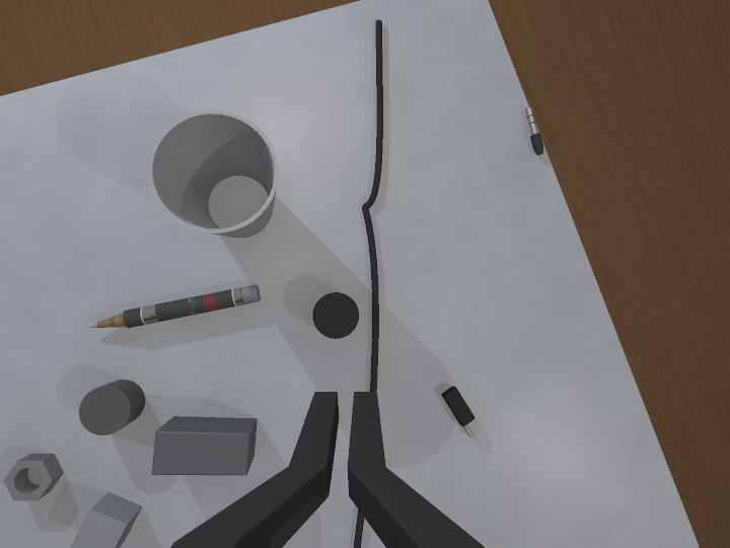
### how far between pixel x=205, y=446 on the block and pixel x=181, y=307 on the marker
11.9 cm

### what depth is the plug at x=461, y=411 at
39.9 cm

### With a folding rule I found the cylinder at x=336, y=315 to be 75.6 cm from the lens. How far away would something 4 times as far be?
302.4 cm

